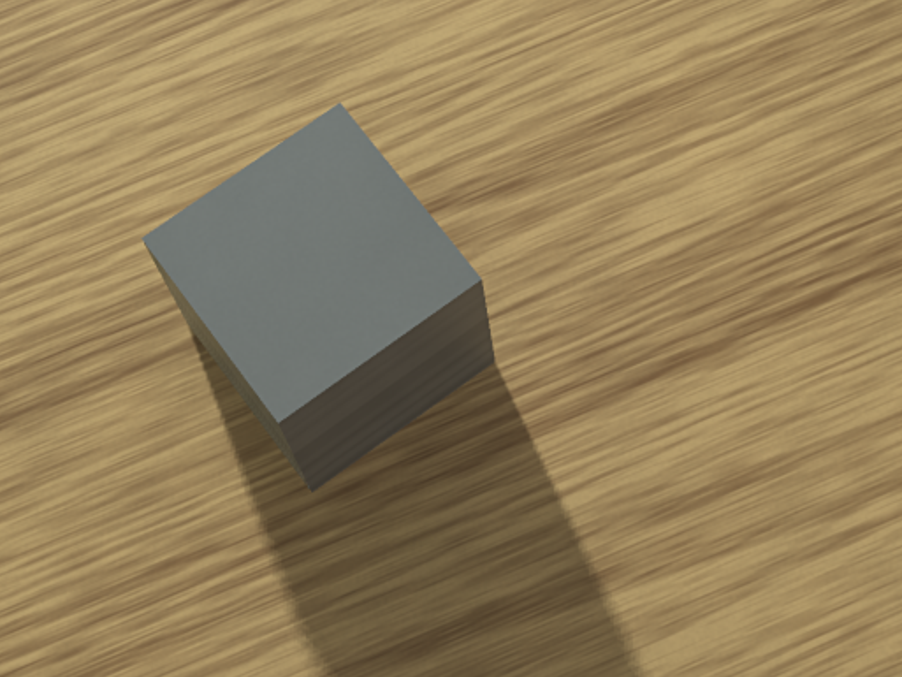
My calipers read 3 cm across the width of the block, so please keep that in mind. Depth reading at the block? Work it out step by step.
Actual size ≈ 3.0 cm (as stated)
Endpoints: (222, 368), (432, 218)
Size in pixels = sqrt((432 - 222)^2 + (368 - 218)^2) = 258 px
Focal length ≈ 2150 px
Distance from the camera = focal length * actual size / size in pixels = 2150 * 3.0 / 258 = 25.0 cm
